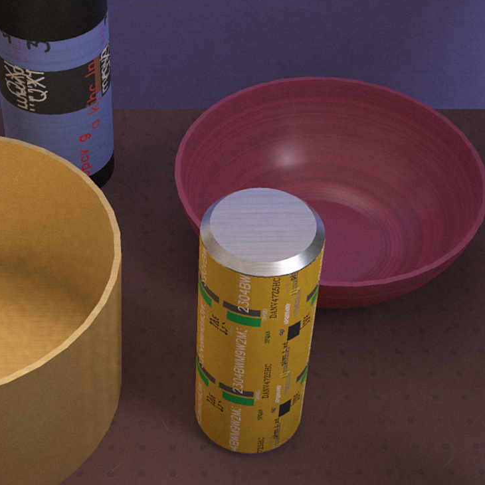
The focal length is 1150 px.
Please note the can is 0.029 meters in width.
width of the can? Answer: 0.029 meters.
